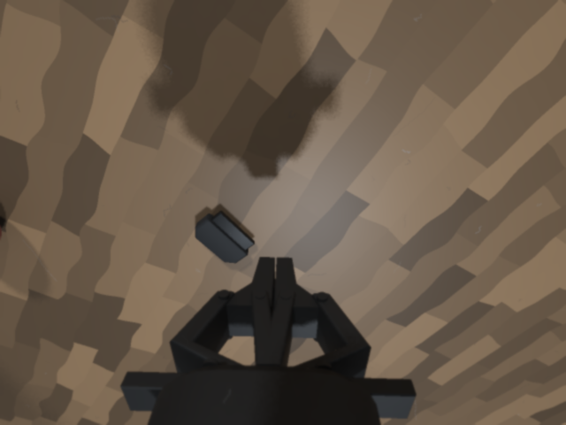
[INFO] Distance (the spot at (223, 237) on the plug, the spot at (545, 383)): 35.9cm
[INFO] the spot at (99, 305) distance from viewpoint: 25.9cm
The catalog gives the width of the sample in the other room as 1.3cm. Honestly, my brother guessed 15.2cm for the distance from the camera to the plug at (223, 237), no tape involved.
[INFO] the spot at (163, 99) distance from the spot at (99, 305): 18.2cm
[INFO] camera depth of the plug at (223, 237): 21.4cm
